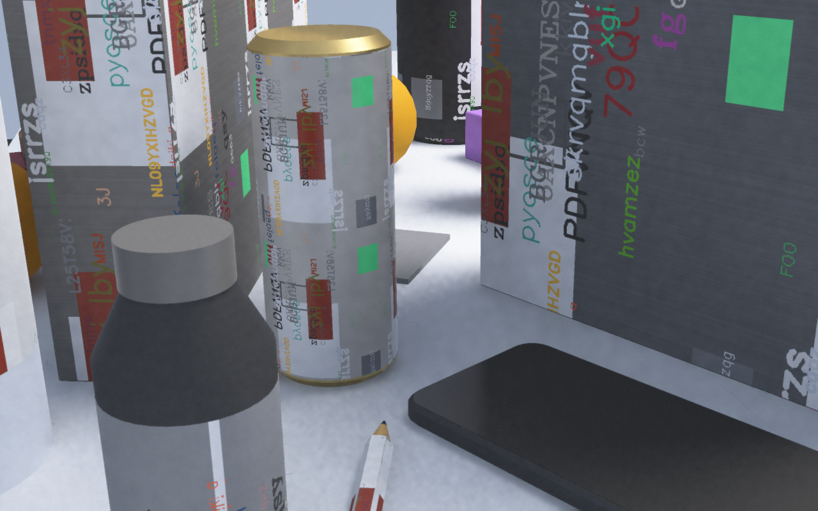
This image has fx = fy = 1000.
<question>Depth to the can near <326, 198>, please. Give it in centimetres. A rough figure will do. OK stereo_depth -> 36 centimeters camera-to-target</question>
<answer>36 centimeters</answer>
